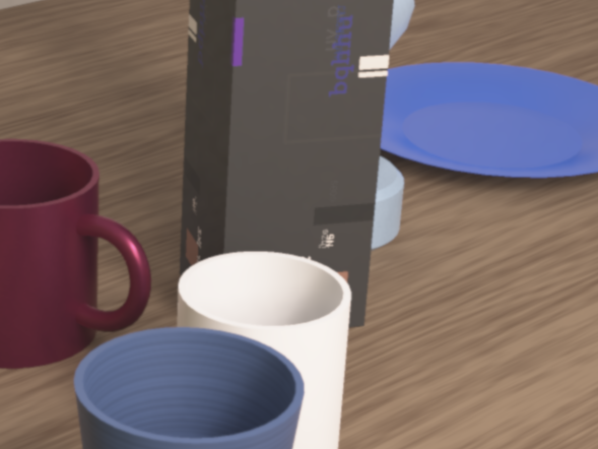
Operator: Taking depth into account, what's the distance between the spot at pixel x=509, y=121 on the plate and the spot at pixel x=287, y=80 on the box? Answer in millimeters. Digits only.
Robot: 354
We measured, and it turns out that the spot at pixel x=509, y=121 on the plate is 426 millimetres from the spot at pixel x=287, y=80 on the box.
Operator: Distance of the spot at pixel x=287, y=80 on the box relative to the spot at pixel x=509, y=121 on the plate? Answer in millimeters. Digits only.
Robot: 426
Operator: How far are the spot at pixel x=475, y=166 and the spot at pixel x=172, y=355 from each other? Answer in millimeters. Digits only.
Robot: 514
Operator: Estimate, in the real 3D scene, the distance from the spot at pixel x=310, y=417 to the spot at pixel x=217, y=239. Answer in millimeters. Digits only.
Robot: 167
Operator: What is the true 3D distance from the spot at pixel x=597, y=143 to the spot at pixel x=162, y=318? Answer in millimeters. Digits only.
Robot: 419
